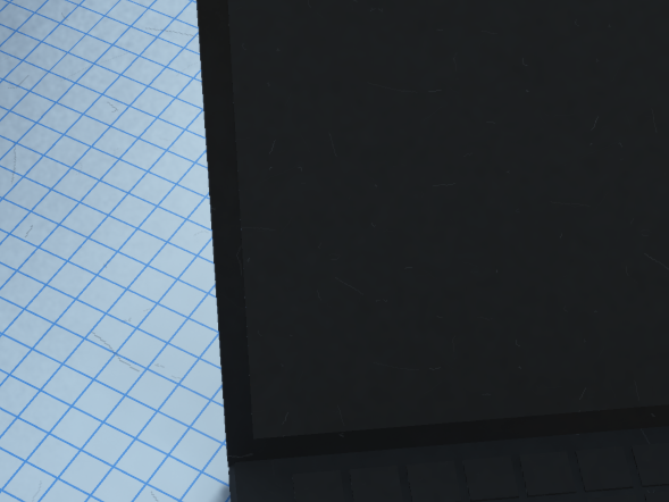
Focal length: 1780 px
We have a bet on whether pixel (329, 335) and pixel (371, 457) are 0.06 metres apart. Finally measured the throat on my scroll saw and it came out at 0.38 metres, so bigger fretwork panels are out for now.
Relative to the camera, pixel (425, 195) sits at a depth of 0.55 metres.
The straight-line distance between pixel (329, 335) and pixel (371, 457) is 0.05 metres.
